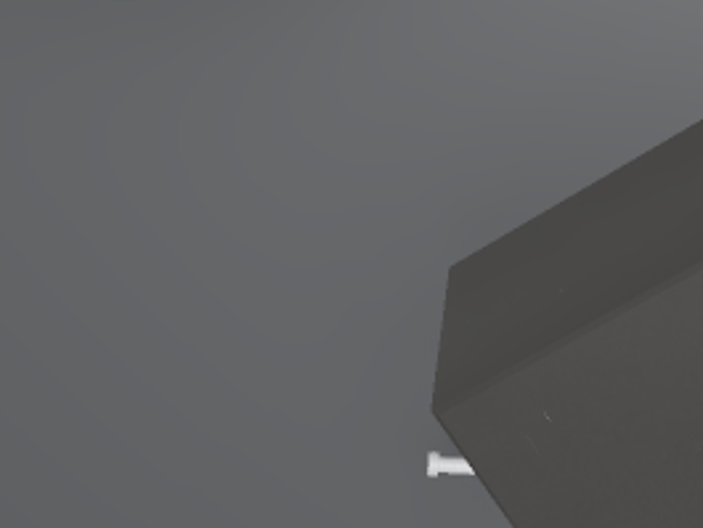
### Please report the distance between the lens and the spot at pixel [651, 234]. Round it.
About 6 inches.

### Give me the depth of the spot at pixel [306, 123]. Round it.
About 8 inches.

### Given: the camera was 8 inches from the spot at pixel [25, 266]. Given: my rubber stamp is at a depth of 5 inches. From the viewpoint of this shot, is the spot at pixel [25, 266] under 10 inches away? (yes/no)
Yes.

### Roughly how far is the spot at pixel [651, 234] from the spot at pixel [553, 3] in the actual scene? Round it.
About 2 inches.

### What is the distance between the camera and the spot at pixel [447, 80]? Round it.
About 7 inches.

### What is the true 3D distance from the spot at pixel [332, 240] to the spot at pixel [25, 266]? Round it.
About 2 inches.

